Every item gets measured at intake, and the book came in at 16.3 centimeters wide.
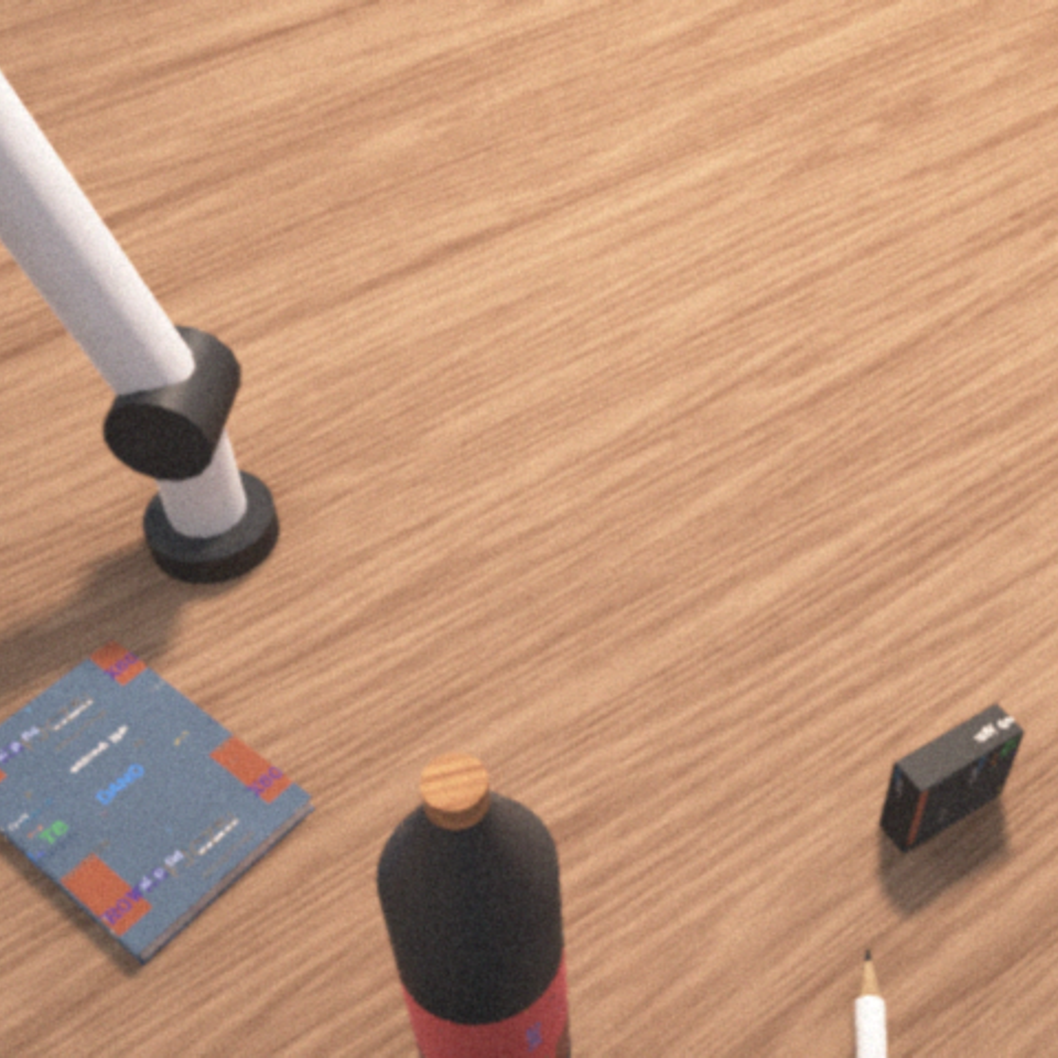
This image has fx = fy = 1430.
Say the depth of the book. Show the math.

Physical span = 16.3 cm, as given
Edge pixels: (46, 877), (201, 710)
Span in the image = sqrt((201 - 46)^2 + (877 - 710)^2) = 228 px
Depth = focal length * physical span / span in the image = 1430 * 16.3 / 228 = 102.2 cm
